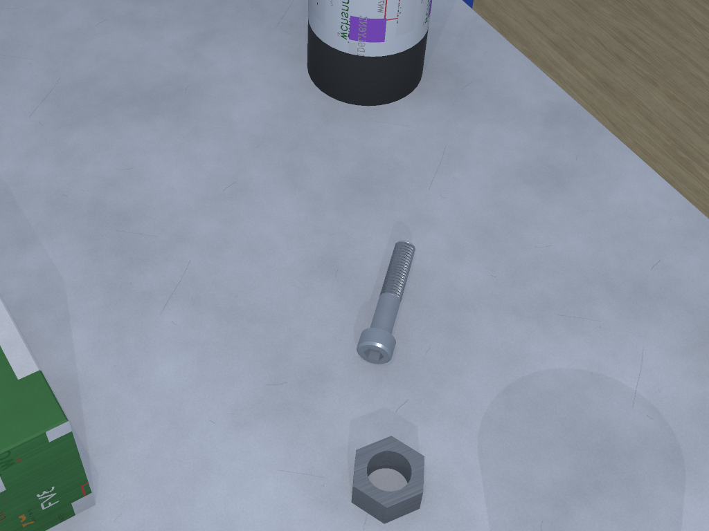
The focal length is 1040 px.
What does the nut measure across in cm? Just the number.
3.2
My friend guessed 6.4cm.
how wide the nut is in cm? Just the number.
3.2
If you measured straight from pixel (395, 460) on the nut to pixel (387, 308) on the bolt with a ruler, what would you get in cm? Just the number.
8.6
